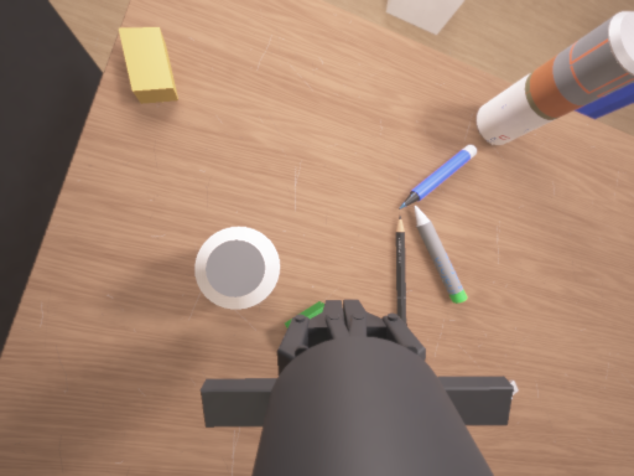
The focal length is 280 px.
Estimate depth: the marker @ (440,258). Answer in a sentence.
The depth of the marker @ (440,258) is 28.8 cm.

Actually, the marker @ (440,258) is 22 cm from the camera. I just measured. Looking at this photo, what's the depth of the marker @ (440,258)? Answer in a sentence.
The camera sees the marker @ (440,258) at a depth of 22 cm.

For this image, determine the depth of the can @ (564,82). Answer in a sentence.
Relative to the camera, the can @ (564,82) sits at a depth of 18.4 cm.

